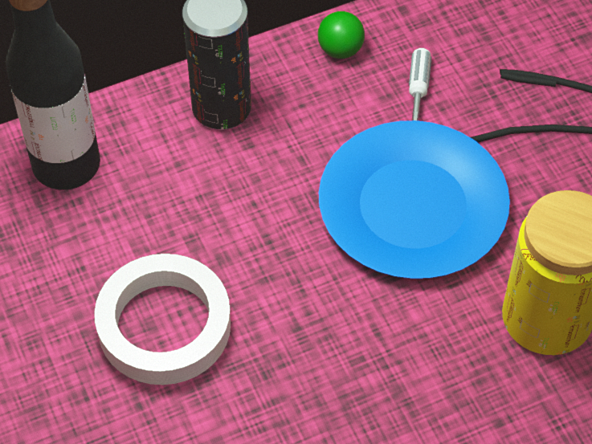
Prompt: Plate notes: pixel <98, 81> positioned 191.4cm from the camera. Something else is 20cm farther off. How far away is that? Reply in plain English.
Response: That comes to 211.4cm.

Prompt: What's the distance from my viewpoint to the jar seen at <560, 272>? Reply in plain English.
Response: 111cm from the camera.

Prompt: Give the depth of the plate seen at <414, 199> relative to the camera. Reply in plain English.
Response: It's 129.2cm away.

